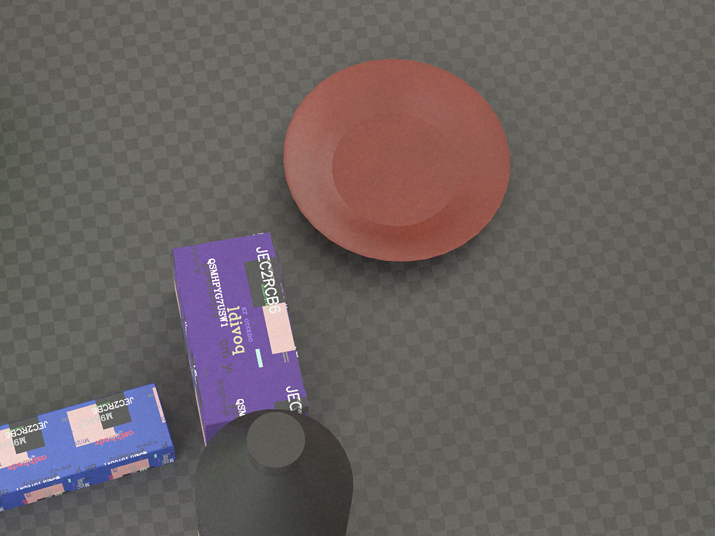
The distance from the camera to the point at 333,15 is 138.7 cm.
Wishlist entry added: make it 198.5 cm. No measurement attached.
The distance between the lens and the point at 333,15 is 138.7 cm.
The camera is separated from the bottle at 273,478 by 93.1 cm.
